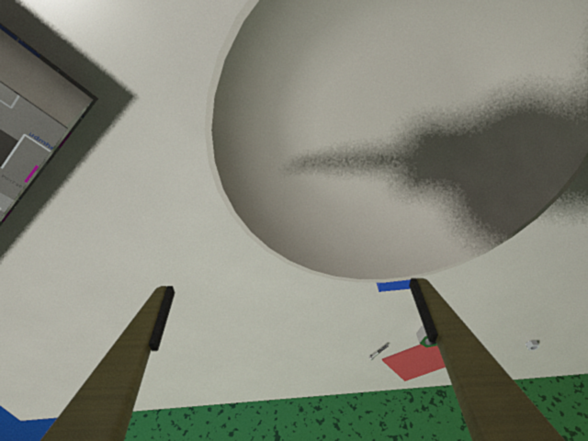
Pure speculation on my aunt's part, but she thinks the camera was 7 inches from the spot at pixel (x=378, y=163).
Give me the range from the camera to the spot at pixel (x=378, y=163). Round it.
About 8 inches
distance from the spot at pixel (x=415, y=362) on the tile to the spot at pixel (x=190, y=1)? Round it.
About 14 inches
